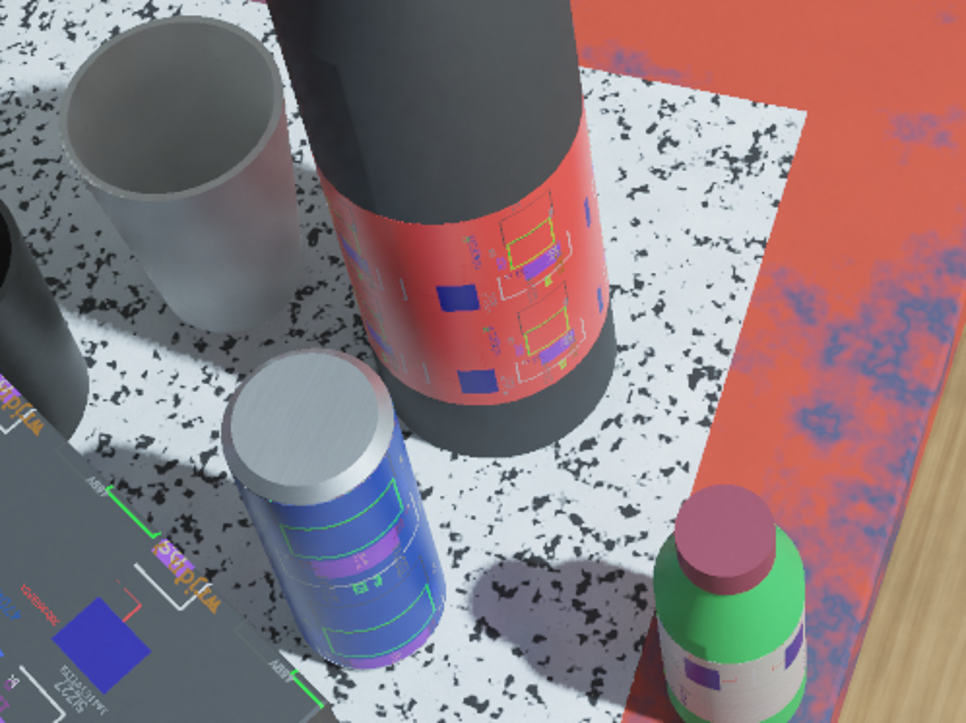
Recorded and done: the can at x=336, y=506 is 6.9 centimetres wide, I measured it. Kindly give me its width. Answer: 6.9 centimetres
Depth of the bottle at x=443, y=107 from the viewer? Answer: 92.7 centimetres
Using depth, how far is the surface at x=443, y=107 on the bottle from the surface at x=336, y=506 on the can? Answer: 17.4 centimetres
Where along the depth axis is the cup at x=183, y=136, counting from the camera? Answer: 121.4 centimetres
